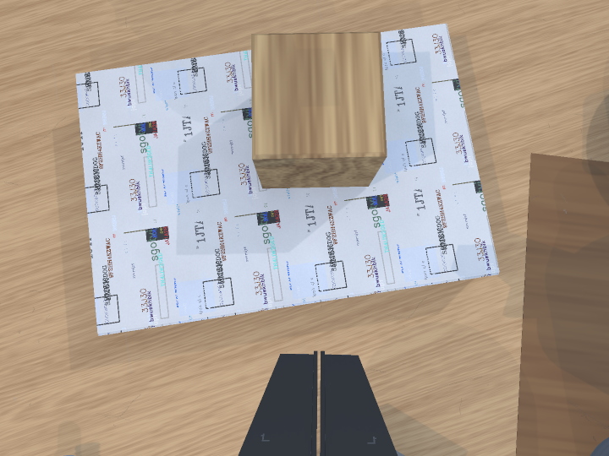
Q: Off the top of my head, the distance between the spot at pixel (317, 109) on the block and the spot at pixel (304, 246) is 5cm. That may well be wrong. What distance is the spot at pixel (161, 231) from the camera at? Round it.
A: 23cm.
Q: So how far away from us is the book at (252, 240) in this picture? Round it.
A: 23cm.
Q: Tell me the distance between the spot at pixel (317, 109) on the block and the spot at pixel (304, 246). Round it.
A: 7cm.
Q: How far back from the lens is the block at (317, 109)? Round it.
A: 18cm.
